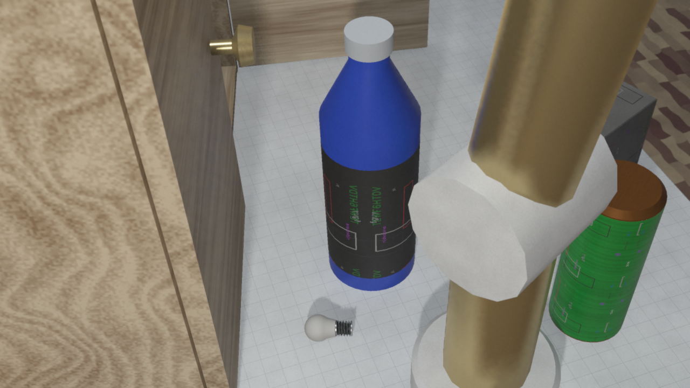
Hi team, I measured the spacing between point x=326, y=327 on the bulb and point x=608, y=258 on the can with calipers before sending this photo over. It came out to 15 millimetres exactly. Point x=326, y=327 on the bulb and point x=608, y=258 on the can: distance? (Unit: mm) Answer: It looks closer to 197 millimetres, so I'd double-check that 15 millimetres.
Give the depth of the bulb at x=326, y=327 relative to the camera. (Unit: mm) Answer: 567 millimetres.
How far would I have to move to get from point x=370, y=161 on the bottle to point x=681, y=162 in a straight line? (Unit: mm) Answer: 1736 millimetres.
